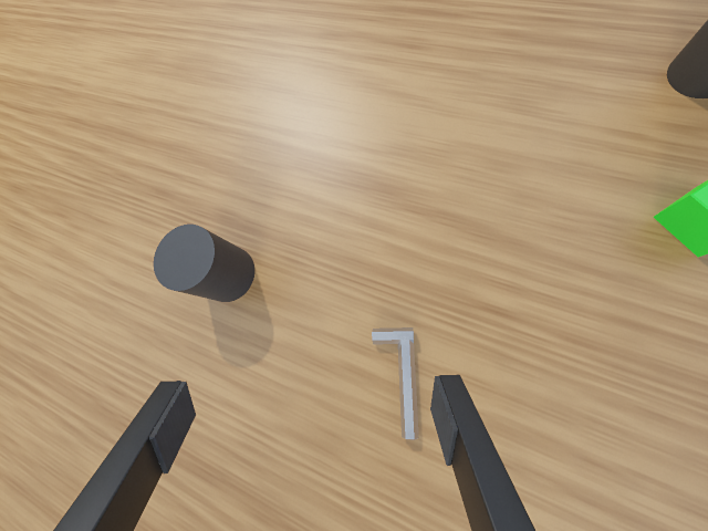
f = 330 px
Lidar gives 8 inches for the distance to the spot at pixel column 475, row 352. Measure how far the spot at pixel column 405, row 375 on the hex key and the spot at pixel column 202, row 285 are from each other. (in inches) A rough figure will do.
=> Approx. 5 inches
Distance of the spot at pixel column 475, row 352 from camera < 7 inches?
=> No
